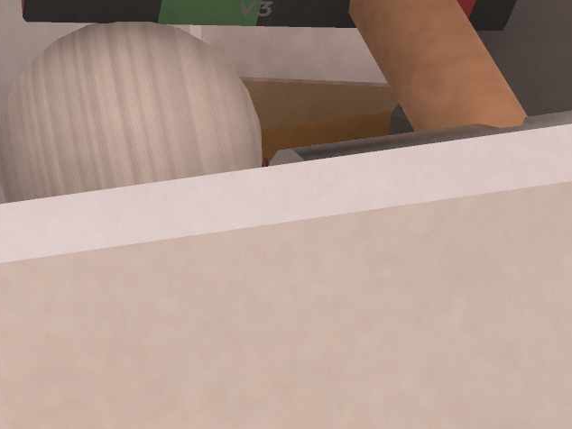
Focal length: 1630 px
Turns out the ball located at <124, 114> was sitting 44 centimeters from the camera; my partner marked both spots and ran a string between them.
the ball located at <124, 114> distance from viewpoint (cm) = 44
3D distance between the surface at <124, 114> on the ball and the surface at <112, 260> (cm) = 11
